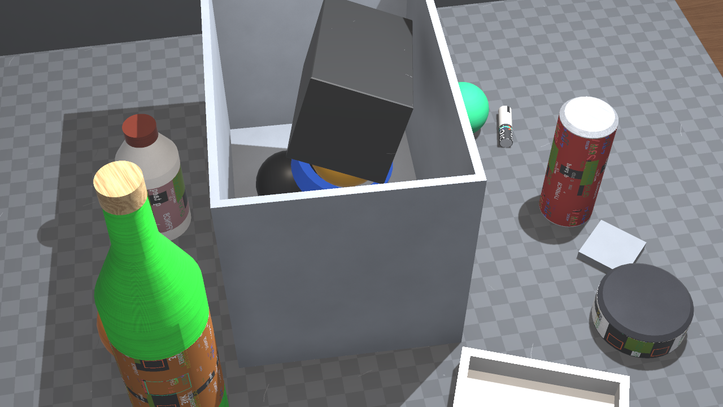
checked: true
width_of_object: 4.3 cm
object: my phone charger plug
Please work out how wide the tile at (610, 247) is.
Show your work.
Distance from the camera ≈ 92.6 cm
Opposite edges: (588, 238), (635, 262)
Size in pixels = √((635 − 588)² + (262 − 238)²) = 53 px
Focal length ≈ 960 px
Physical size = distance from the camera × size in pixels ÷ focal length = 92.6 × 53 ÷ 960 = 5.1 cm
